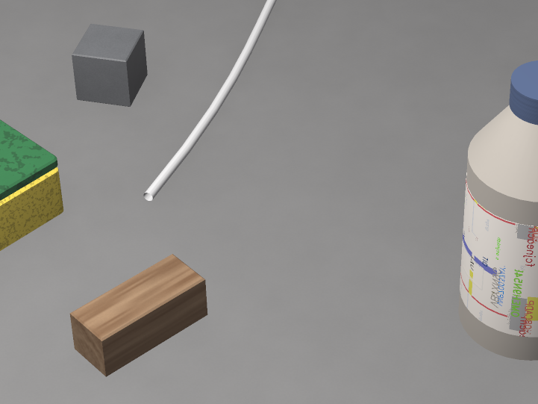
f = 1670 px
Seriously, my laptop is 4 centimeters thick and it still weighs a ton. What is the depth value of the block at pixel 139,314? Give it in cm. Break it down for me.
True size ≈ 6.6 cm
Opposite edges: (78, 351), (200, 276)
Size in pixels = √((200 − 78)² + (351 − 276)²) = 143 px
Distance = focal length × true size / size in pixels = 1670 × 6.6 / 143 = 77.1 cm
